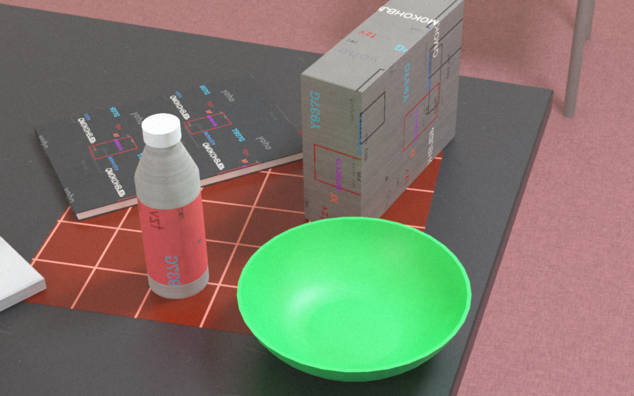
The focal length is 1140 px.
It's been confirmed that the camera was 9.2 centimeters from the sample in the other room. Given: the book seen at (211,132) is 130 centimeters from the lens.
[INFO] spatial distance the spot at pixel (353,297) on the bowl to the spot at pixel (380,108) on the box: 18.5 centimeters.
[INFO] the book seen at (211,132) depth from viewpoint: 130 centimeters.
